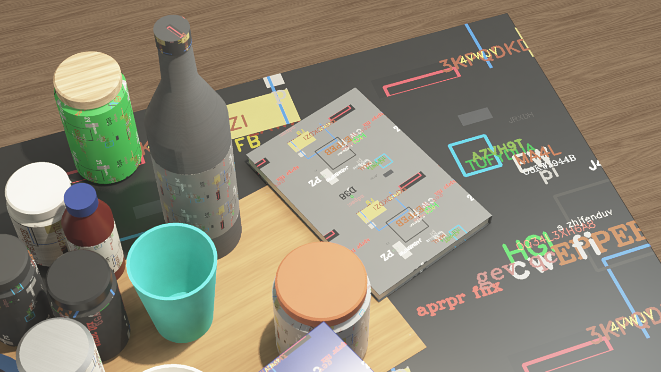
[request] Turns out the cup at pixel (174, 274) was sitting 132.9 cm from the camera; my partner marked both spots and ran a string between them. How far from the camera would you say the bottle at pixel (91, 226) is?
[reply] 127.7 cm.
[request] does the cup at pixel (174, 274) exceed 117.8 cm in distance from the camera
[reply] Yep.
